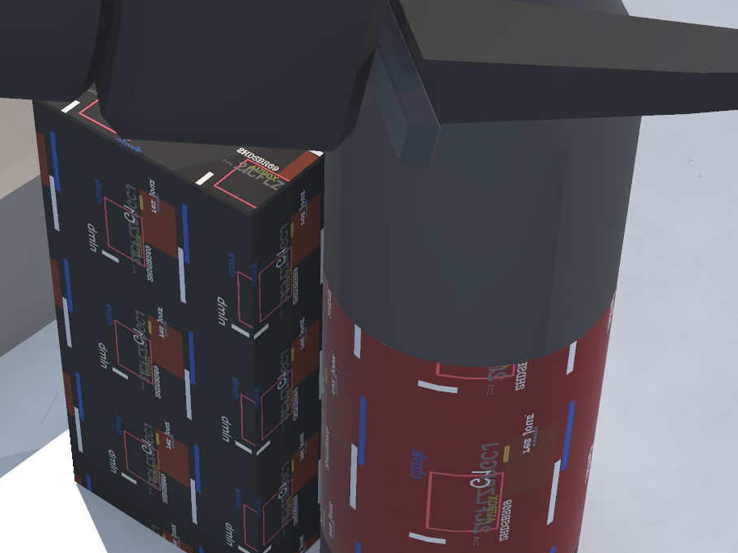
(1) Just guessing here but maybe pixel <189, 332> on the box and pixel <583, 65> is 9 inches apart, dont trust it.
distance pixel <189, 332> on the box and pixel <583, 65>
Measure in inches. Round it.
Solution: 11 inches
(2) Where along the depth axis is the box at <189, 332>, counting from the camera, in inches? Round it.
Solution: 26 inches
